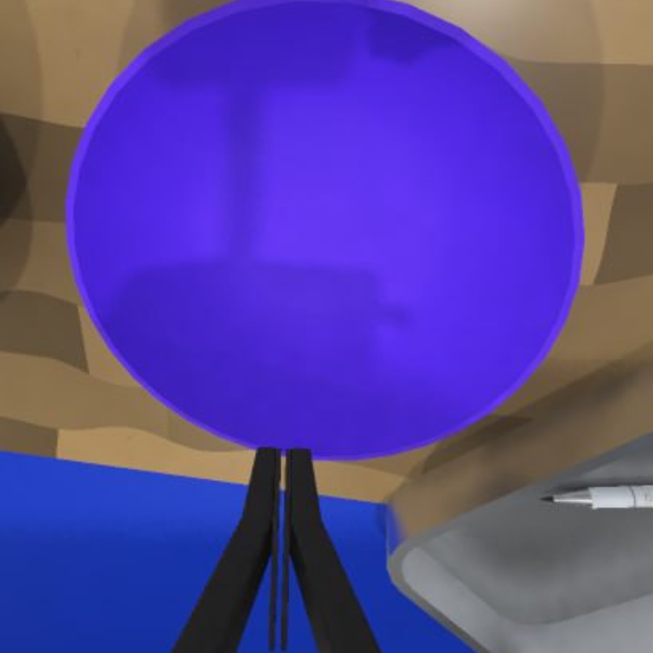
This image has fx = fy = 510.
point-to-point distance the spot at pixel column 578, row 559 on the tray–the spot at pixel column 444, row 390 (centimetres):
19
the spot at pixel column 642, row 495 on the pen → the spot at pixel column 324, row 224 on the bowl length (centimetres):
23
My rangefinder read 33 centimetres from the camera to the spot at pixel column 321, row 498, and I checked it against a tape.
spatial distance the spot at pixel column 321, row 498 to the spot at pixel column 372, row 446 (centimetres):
11
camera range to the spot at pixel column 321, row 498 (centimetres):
33
